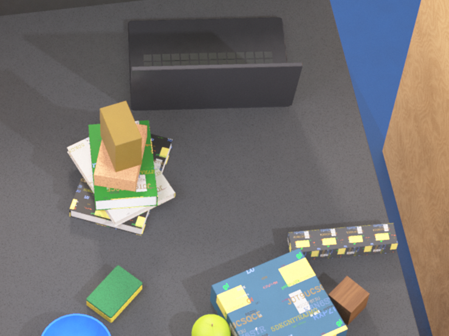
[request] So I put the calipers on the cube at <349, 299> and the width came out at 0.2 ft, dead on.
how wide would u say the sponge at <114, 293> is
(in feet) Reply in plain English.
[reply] 0.2 ft
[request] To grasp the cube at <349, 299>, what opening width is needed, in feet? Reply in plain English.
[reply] 0.2 ft wide.
